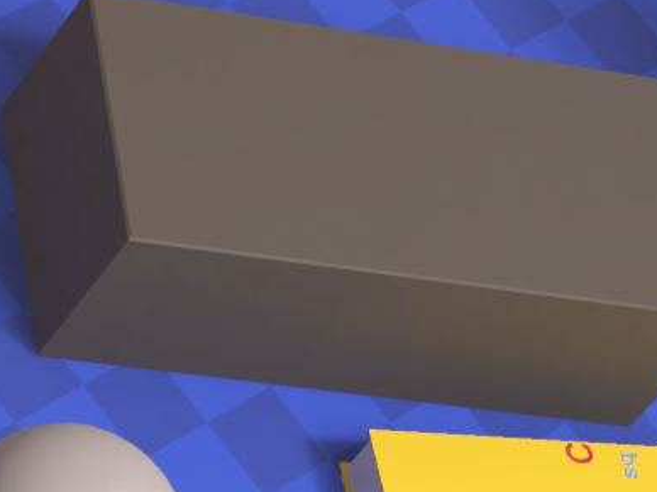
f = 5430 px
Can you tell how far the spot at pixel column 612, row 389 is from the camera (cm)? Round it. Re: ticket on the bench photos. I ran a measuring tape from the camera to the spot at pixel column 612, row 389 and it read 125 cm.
125
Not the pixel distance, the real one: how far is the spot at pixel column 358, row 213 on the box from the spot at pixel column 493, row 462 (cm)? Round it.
7
